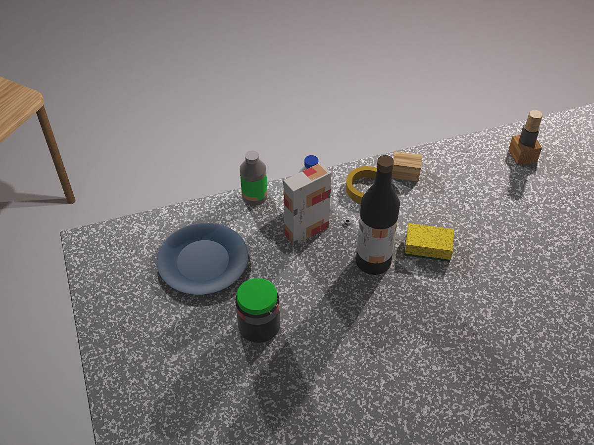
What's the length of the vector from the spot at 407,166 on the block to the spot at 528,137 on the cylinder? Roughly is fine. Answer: 0.3m
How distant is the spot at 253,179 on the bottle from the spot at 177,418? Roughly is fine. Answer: 0.5m
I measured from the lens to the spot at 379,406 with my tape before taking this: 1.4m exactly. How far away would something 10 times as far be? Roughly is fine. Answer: 14m
